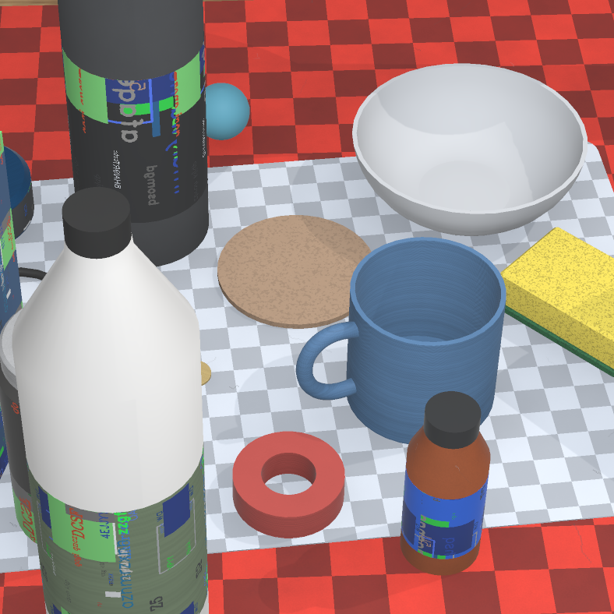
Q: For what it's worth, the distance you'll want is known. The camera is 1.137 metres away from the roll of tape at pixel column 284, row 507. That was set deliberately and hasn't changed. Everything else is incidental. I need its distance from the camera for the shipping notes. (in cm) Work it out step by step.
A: Depth = 113.7 cm (from the question)
No estimate is needed, so the answer is 113.7 cm.
